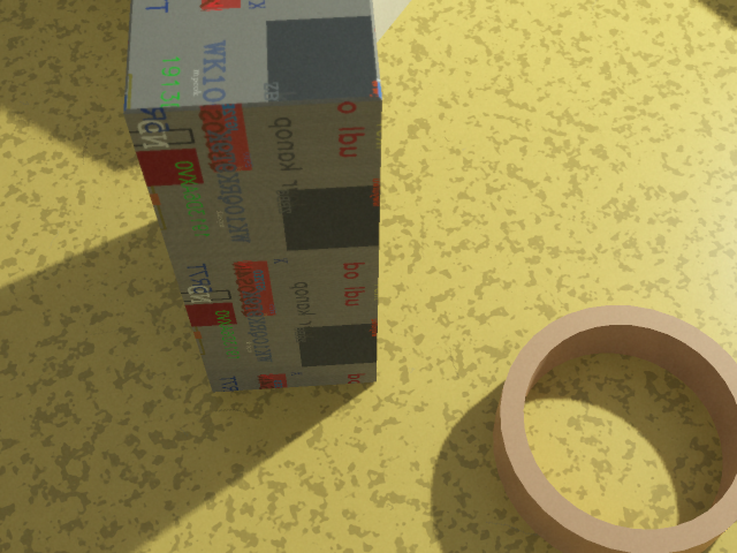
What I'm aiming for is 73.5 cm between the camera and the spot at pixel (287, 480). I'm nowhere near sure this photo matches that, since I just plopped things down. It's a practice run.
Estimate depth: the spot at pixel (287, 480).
Roughly 37.4 cm.

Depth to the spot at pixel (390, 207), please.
Roughly 43.3 cm.

